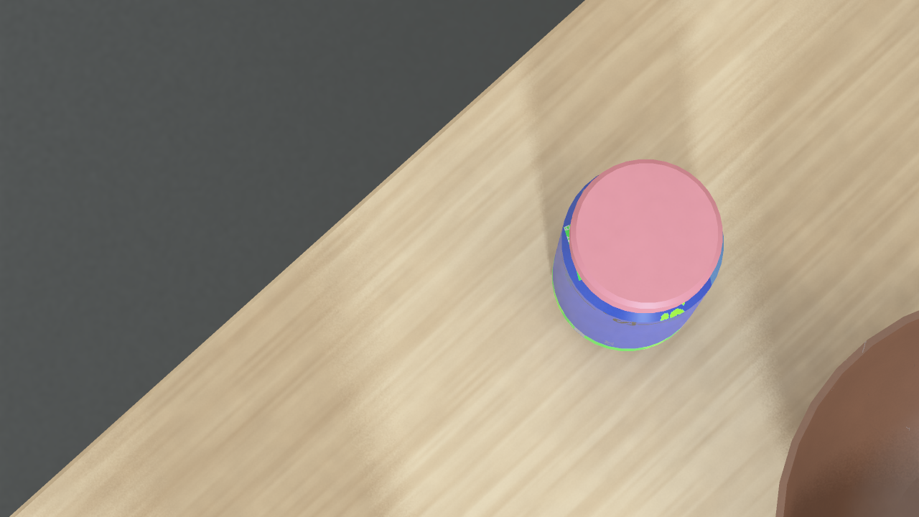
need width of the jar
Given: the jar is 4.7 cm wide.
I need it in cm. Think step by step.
True span = 4.7 cm (given)
So the width is 4.7 cm.
